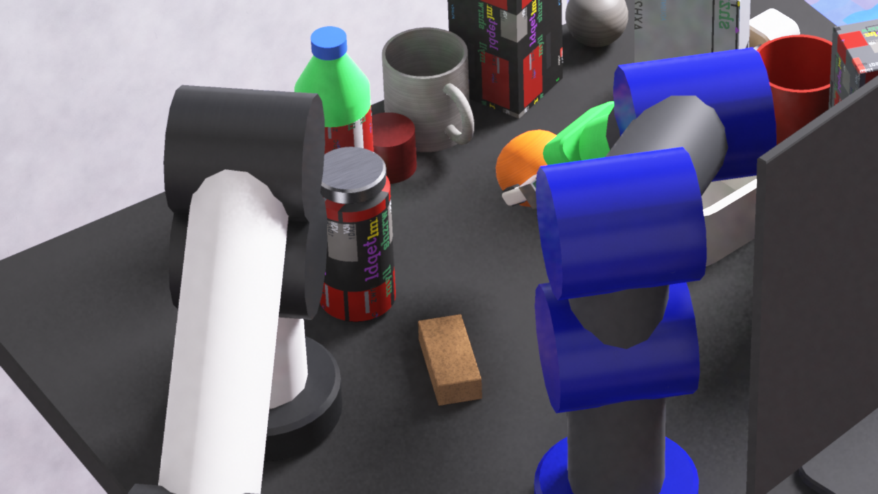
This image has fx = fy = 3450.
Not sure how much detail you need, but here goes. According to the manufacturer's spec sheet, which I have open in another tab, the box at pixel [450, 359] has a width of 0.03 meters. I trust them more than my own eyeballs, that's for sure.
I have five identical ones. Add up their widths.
0.15 meters

